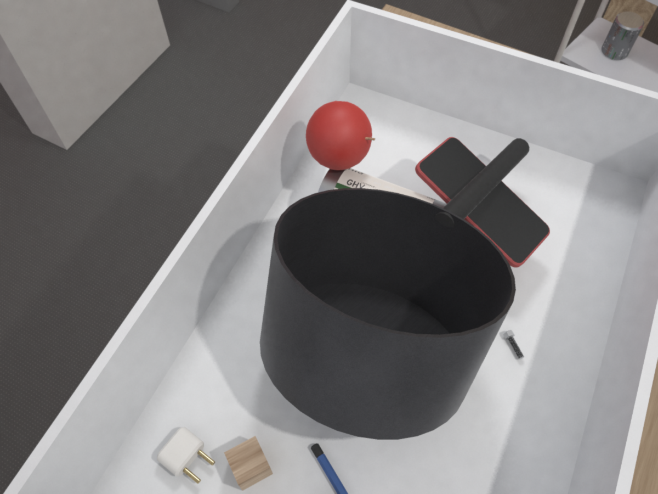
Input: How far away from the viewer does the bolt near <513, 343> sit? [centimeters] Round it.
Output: 61 cm
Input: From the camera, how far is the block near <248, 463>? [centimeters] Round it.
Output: 53 cm
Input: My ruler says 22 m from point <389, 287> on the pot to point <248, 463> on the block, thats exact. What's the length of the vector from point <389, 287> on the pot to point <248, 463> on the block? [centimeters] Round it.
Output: Roughly 22 cm. The 22 m figure must have the wrong number or unit.
